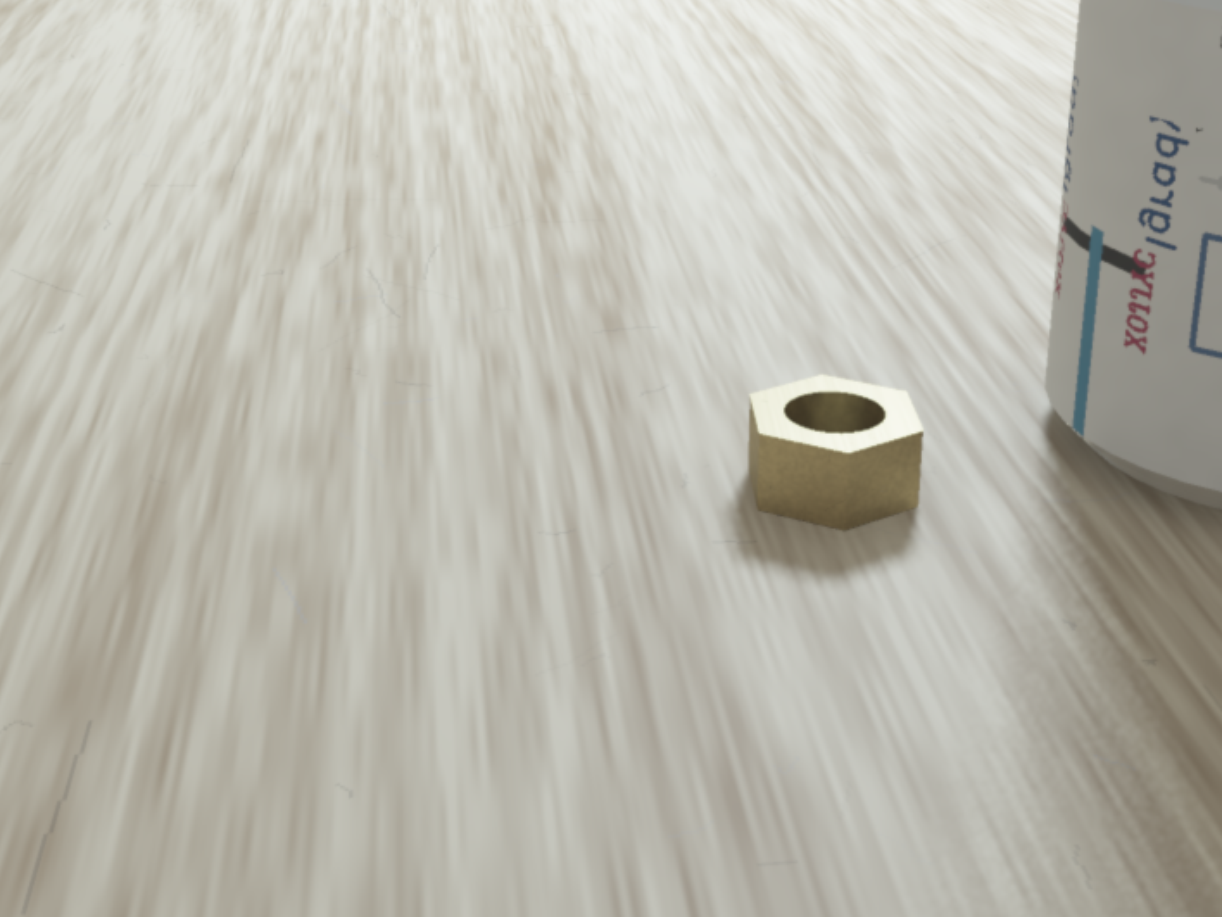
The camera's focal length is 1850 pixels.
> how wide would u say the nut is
Approximately 2.7 centimeters.
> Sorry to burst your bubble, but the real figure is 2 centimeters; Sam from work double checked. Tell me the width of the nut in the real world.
The stated value is 2 centimeters.
